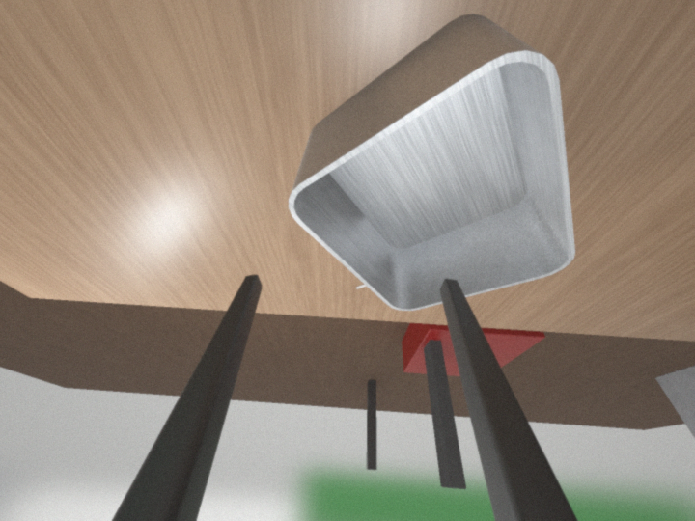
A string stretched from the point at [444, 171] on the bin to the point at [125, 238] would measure 31.4 centimeters.
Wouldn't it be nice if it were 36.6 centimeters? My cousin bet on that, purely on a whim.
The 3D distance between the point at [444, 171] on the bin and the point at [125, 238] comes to 31.4 centimeters.
